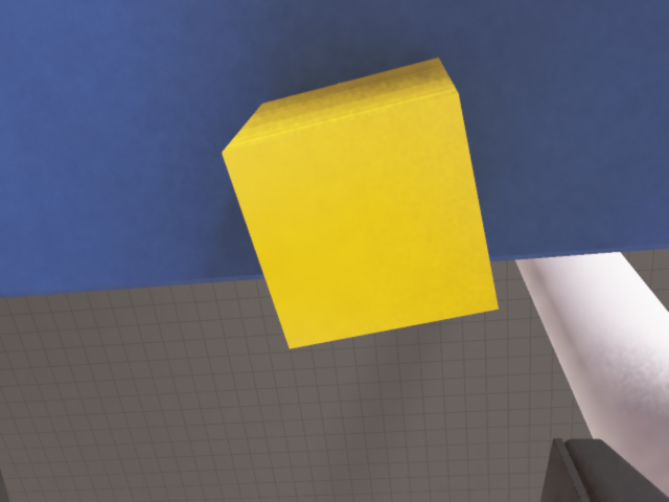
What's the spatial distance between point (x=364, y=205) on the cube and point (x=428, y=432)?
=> 1.305 m.
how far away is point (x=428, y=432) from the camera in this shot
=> 1.319 m.
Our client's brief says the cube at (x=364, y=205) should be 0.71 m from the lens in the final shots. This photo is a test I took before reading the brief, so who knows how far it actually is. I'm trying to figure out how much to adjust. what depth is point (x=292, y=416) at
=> 1.326 m.
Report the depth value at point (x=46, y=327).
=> 1.276 m.
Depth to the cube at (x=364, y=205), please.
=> 0.085 m.
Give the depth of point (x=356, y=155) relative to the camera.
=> 0.082 m.
